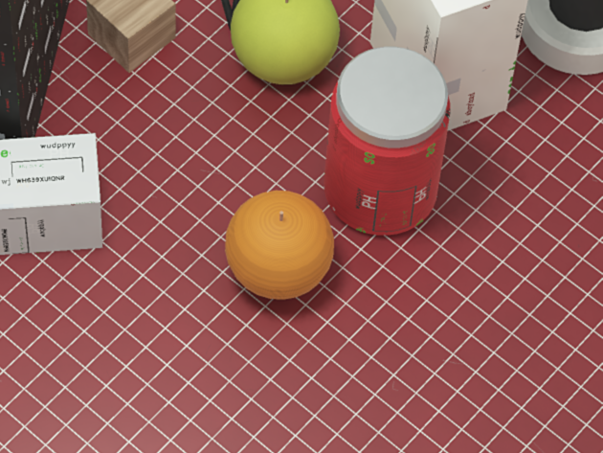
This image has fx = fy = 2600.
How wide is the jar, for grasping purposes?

0.08 m.

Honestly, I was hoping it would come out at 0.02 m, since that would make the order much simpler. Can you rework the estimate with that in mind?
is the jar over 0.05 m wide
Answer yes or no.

Yes.

